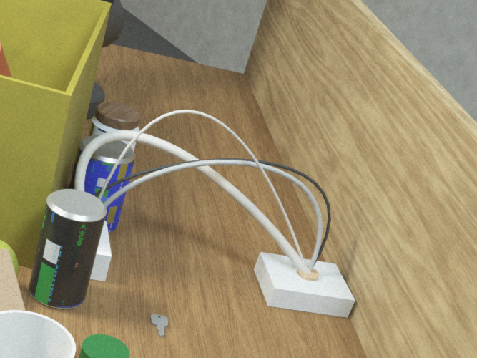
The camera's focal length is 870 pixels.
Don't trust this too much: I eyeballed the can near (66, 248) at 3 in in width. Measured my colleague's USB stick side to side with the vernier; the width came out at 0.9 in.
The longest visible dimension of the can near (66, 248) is 5.2 in.
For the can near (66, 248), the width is 2.5 in.
